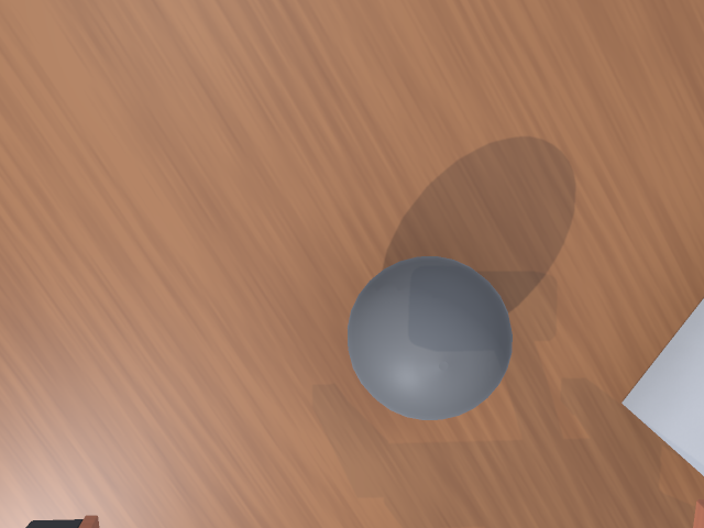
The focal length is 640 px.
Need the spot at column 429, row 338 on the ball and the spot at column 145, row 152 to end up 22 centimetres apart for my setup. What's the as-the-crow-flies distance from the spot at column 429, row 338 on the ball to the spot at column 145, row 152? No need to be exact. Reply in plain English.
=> Around 13 centimetres.
